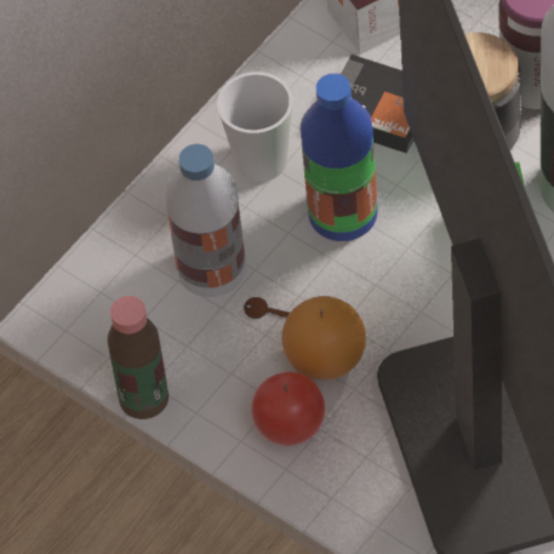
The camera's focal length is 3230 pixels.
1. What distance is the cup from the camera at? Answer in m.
2.99 m
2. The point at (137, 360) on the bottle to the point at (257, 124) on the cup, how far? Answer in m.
0.32 m
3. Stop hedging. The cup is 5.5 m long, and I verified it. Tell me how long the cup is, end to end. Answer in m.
That 5.5 m doesn't fit this picture. I'd estimate 0.1 m.
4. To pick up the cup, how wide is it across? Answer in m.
0.06 m
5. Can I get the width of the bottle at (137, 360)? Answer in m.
0.04 m
